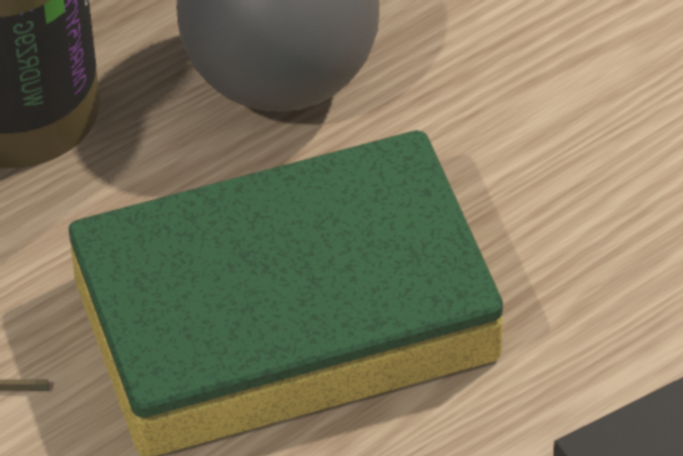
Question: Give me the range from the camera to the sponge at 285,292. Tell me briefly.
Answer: Estimated at 925 mm.

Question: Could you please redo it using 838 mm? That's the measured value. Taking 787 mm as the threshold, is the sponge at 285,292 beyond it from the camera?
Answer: yes

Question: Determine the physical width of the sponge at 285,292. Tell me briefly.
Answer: 63 mm

